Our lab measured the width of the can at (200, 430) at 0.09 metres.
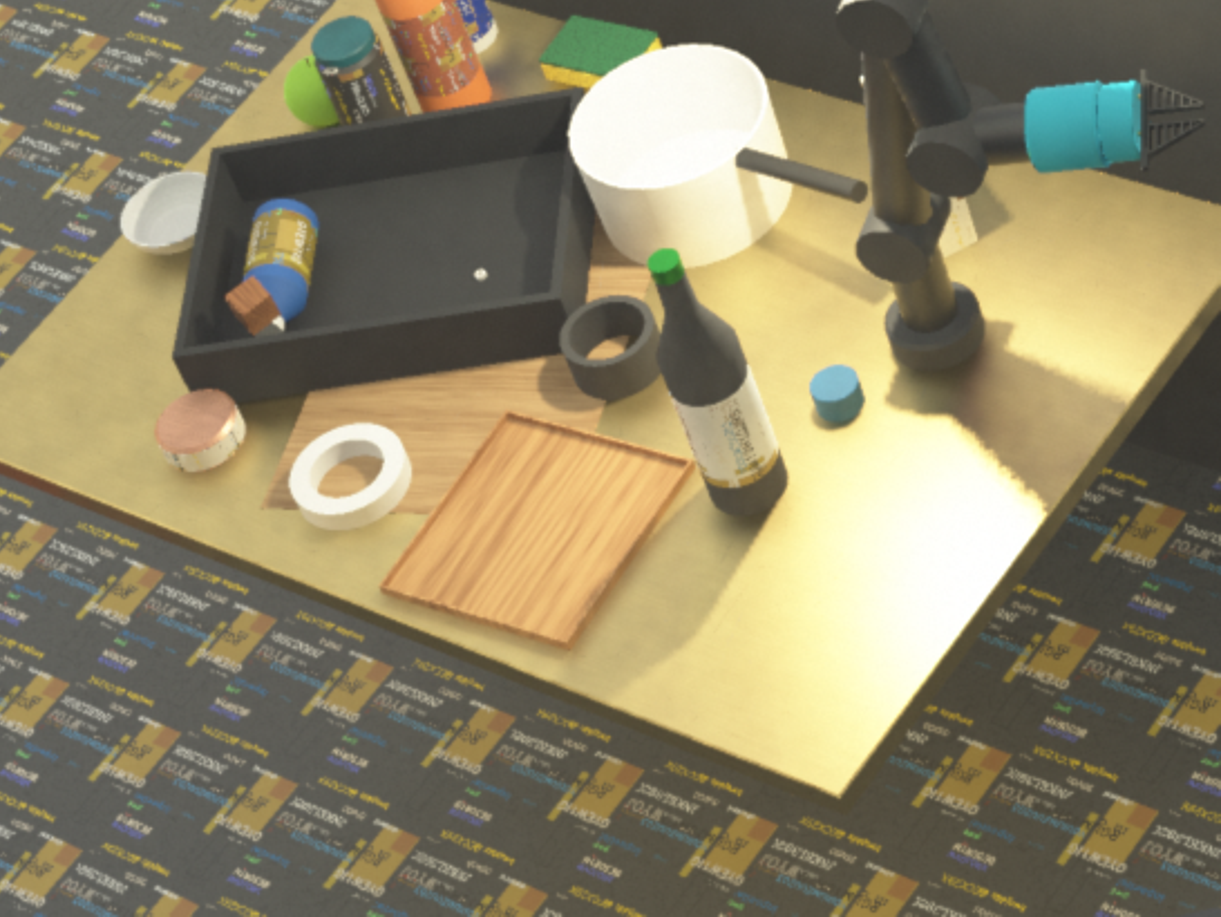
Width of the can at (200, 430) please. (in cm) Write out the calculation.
Actual span = 9.0 cm (your figure)
Answer: 9.0 cm
